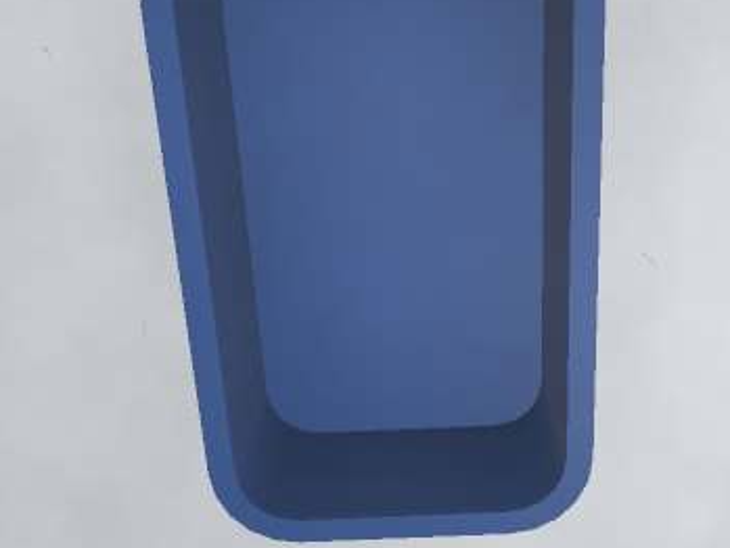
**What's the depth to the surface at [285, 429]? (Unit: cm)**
It's roughly 24.2 centimetres from the lens.

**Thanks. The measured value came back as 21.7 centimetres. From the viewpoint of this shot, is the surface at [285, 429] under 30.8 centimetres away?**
yes

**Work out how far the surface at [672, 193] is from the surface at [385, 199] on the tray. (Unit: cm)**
Straight line: 6.9 centimetres.

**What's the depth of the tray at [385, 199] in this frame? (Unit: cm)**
The camera is 20 centimetres from the tray at [385, 199].

